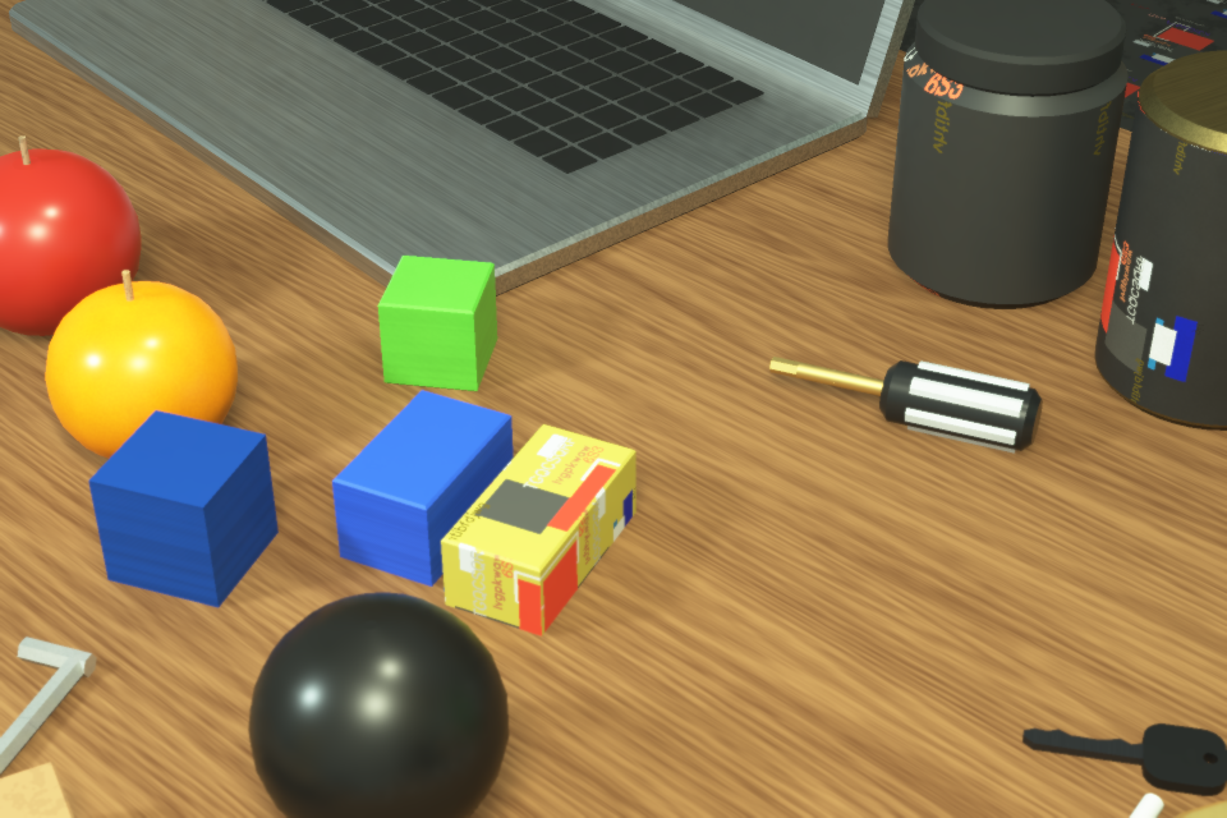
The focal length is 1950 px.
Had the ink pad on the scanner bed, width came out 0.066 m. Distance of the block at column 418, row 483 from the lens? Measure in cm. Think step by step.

Real span: about 3.7 cm
Edges: (364, 449), (466, 511)
Span in the image = sqrt((466 - 364)^2 + (511 - 449)^2) = 119 px
Depth = focal length * real span / span in the image = 1950 * 3.7 / 119 = 60.6 cm
